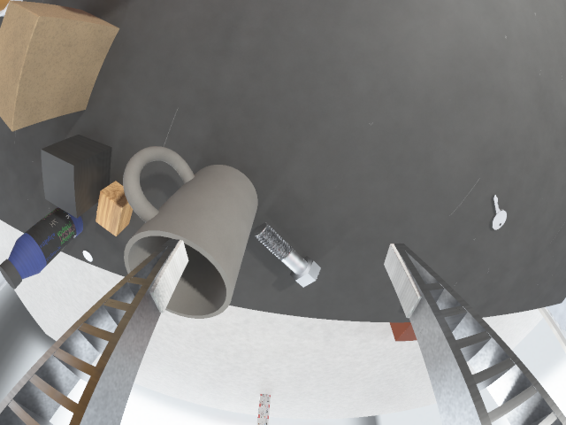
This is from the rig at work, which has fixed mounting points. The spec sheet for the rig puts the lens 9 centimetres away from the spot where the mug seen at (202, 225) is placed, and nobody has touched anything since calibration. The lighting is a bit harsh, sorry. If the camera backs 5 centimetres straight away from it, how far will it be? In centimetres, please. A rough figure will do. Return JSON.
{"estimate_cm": 14}
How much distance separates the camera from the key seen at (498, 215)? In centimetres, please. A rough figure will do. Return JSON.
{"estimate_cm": 15}
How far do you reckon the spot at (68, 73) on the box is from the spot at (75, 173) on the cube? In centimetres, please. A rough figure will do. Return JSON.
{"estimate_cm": 7}
